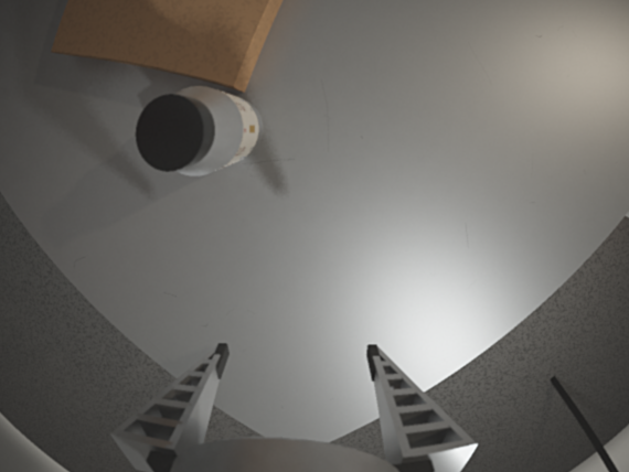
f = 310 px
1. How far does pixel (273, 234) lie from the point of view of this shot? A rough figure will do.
around 0.21 meters
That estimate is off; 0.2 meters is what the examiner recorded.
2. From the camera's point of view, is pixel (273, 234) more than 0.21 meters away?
nope
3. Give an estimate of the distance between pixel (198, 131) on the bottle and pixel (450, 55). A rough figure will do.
around 0.16 meters
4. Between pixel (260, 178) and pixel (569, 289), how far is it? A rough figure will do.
around 1.48 meters
